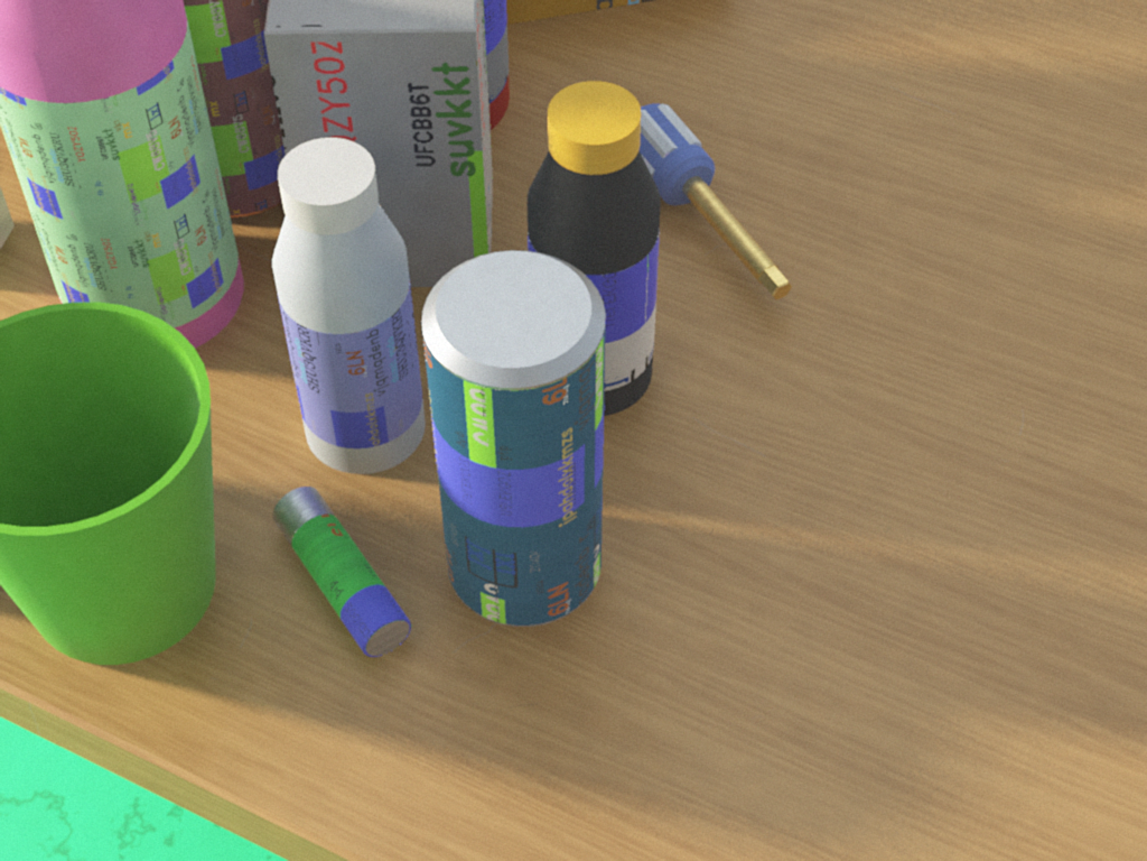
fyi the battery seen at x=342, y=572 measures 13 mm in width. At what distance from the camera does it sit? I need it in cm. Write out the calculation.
Real size ≈ 1.3 cm (your figure)
Edge pixels: (320, 585), (363, 555)
Size in the image = √((363 − 320)² + (585 − 555)²) = 52 px
Focal length ≈ 1790 px
Distance from the camera = focal length × real size / size in the image = 1790 × 1.3 / 52 = 44.8 cm
